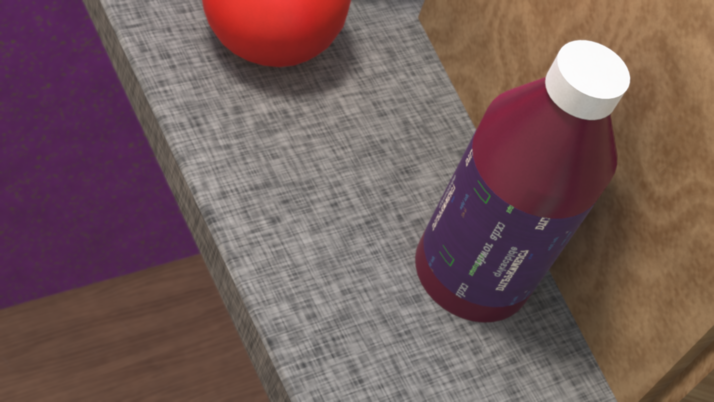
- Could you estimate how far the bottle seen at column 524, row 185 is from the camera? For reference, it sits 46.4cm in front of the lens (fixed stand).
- 46.4cm
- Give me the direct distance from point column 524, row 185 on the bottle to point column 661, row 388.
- ~12.7cm
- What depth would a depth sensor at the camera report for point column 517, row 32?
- ~56.4cm
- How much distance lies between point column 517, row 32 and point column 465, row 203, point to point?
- ~11.3cm
